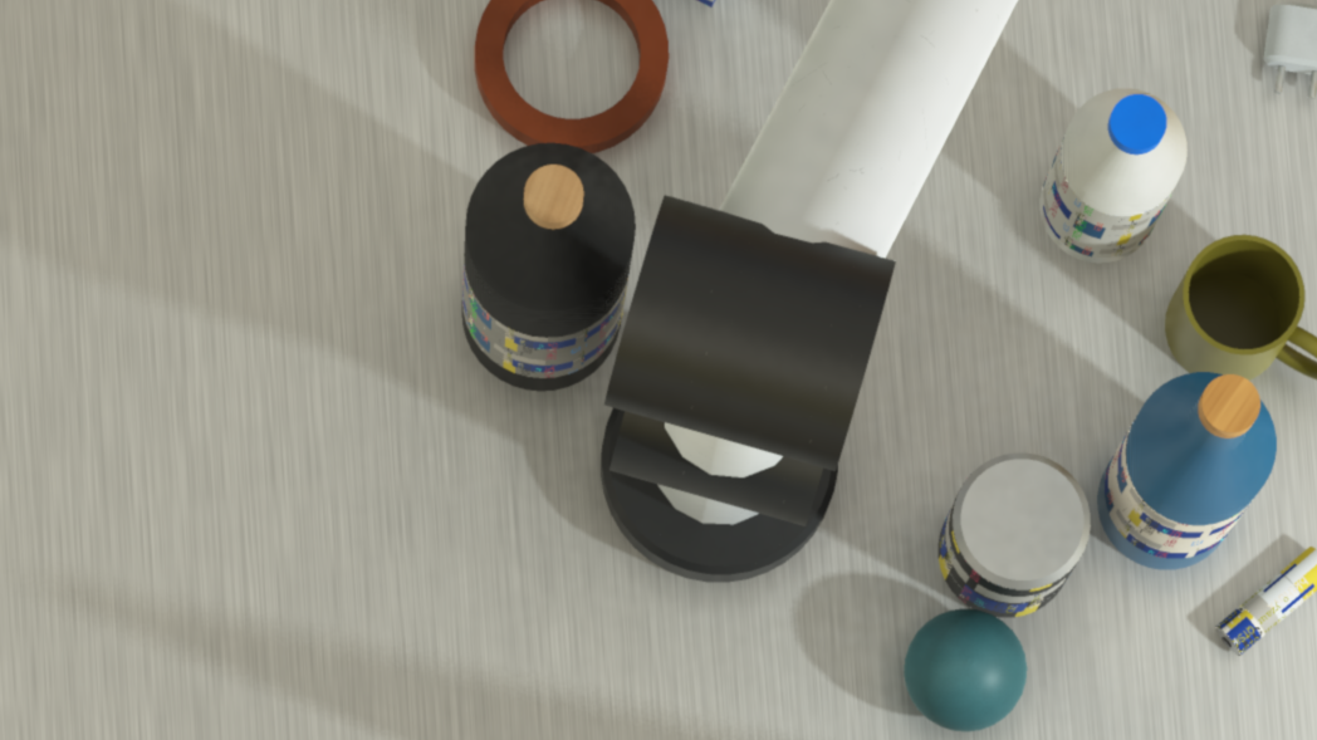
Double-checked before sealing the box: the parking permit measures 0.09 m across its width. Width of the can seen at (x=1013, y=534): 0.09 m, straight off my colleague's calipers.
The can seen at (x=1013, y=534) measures 0.09 m across.
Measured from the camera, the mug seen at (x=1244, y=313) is 4.61 m away.
